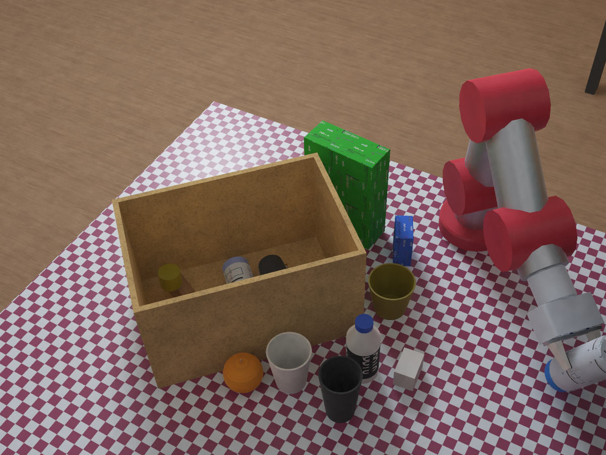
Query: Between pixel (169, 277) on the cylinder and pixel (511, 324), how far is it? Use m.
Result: ~0.6 m.
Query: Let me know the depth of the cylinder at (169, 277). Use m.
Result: ~1.4 m.
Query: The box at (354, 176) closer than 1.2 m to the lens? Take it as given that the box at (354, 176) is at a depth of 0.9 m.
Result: Yes.
